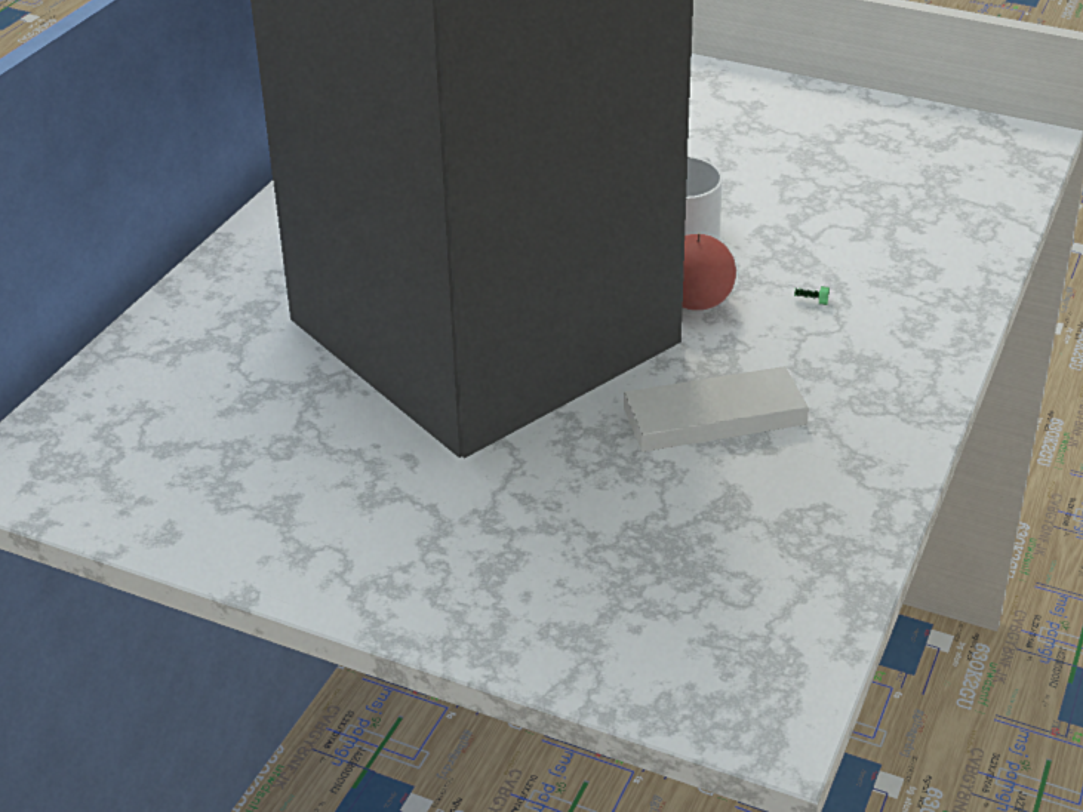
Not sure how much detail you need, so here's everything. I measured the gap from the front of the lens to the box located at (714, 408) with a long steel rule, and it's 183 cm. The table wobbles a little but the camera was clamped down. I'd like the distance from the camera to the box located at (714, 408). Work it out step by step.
Depth ≈ 183.0 cm (from the question)
So the depth is 183.0 cm.
